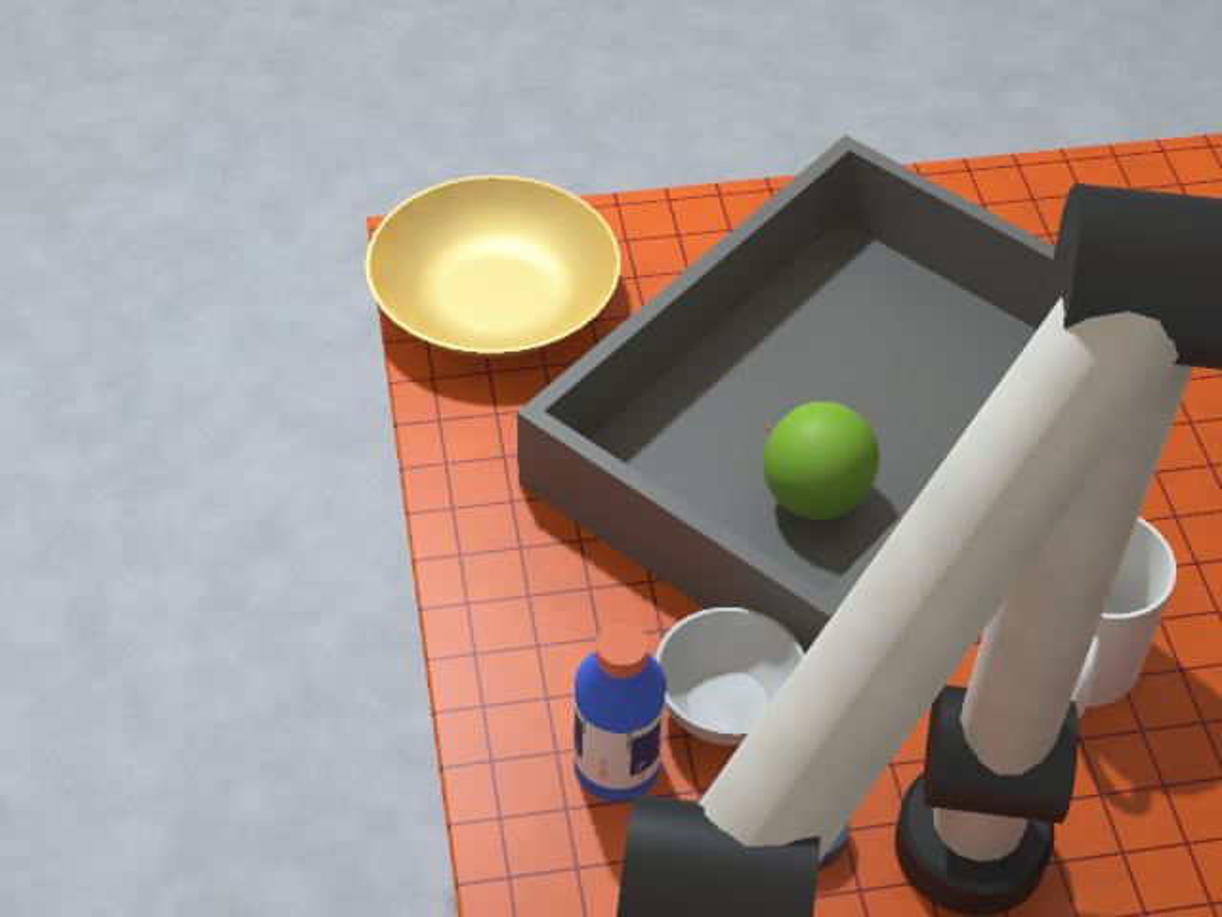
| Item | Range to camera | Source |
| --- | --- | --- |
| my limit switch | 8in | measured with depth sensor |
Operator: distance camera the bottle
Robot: 46.7in
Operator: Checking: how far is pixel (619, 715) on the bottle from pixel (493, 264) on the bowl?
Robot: 19.2in
